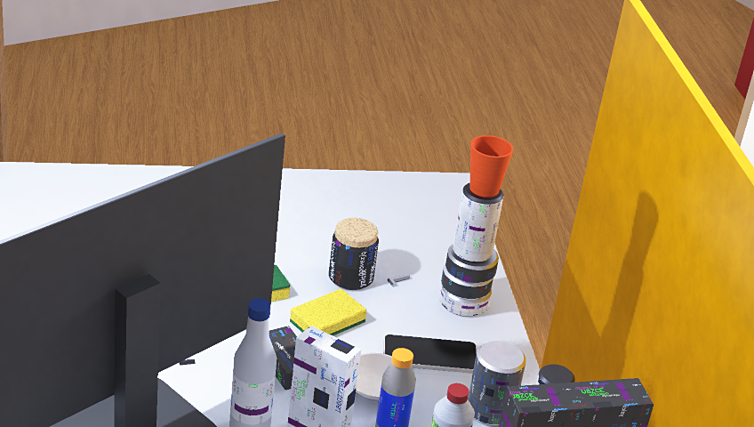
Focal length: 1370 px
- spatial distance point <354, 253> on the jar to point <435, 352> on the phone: 0.22 metres.
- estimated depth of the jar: 2.27 metres.
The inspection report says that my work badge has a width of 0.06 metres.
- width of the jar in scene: 0.08 metres.
